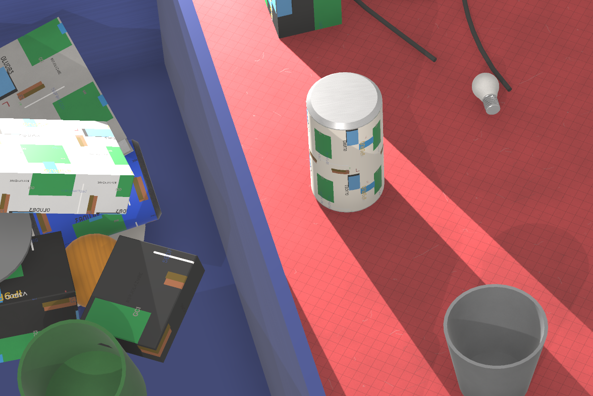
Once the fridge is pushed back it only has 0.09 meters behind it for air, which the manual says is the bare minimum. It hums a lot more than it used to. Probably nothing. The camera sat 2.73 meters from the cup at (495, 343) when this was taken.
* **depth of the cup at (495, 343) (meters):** 2.73
